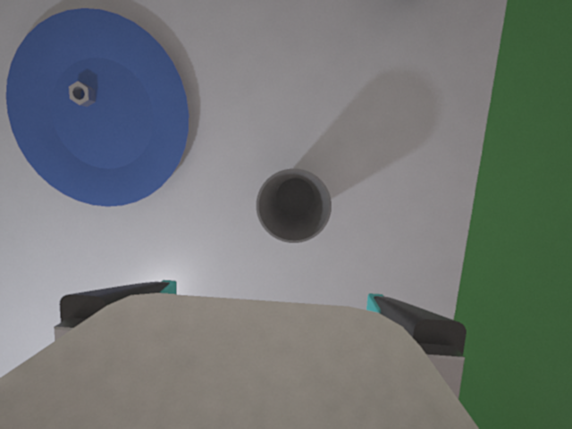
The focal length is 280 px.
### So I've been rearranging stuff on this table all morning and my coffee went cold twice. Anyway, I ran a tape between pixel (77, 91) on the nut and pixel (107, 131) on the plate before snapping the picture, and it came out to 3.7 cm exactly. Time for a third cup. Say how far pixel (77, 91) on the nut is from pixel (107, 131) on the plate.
Using the given value, 3.7 cm.

